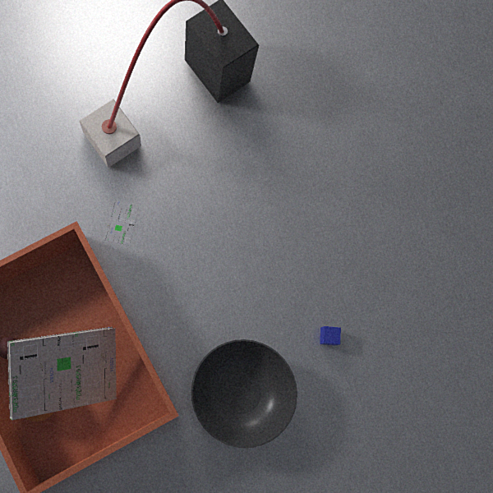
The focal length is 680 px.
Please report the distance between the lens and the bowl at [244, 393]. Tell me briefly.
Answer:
1.31 meters.
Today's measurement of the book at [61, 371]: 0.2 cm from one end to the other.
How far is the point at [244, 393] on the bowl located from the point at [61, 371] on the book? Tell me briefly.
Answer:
Estimated: 0.35 meters.
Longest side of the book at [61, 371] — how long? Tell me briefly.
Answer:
0.2 cm can't be right. It looks like about 0.2 meters.
